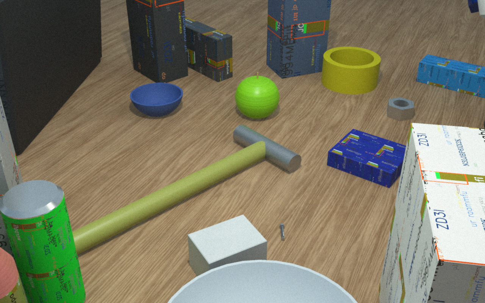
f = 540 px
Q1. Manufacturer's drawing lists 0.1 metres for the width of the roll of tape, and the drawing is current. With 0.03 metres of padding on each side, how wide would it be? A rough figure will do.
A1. 0.16 metres

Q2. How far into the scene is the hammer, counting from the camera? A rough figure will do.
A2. ~0.7 metres

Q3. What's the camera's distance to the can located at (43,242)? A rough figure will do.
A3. ~0.48 metres

